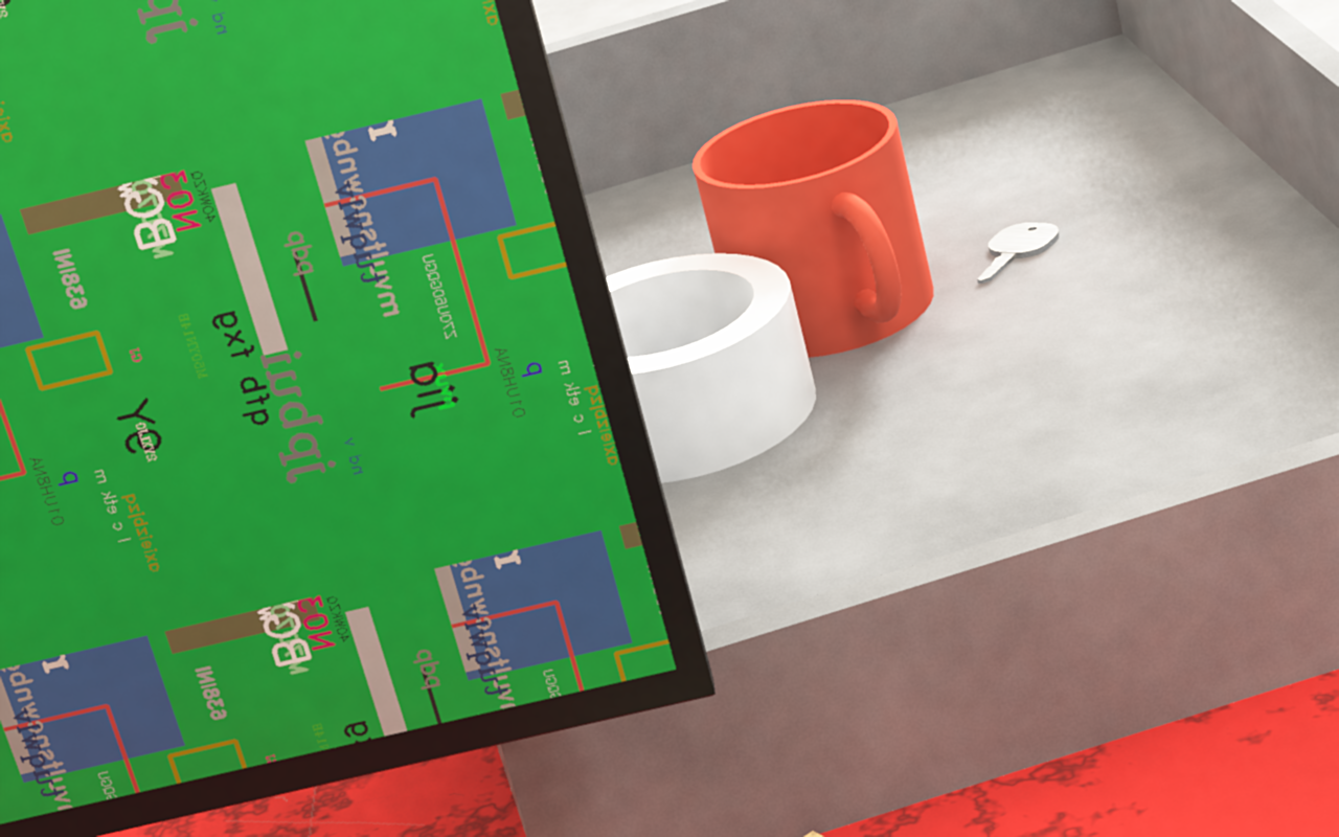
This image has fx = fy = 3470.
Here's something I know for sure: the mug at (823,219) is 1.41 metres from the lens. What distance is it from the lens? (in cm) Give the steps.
Distance = 141.0 cm, as given
Answer: 141.0 cm
